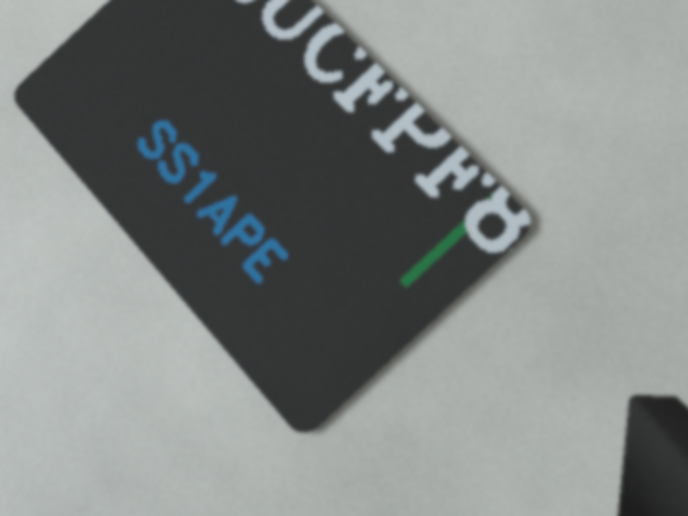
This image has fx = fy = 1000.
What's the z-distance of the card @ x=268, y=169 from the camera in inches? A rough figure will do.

7 inches

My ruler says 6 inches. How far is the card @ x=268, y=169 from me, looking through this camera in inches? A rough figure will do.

6 inches

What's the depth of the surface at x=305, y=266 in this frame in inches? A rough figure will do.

6 inches

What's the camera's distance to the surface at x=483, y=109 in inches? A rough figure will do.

6 inches

